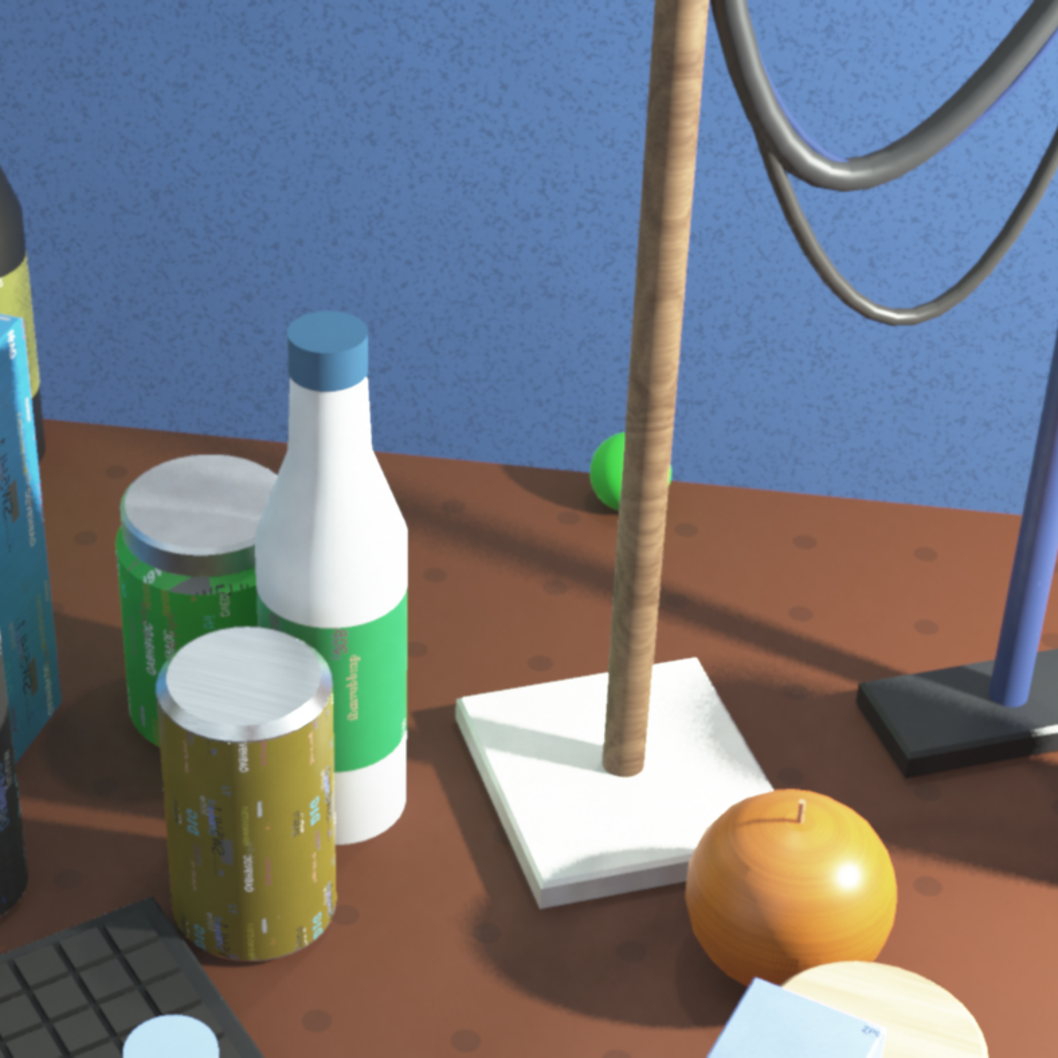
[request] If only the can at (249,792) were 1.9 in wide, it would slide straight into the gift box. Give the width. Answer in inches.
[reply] 2.5
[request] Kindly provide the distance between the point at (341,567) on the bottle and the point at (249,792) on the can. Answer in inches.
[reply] 3.7
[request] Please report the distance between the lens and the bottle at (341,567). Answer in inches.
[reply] 36.5
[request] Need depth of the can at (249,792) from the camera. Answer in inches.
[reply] 35.4
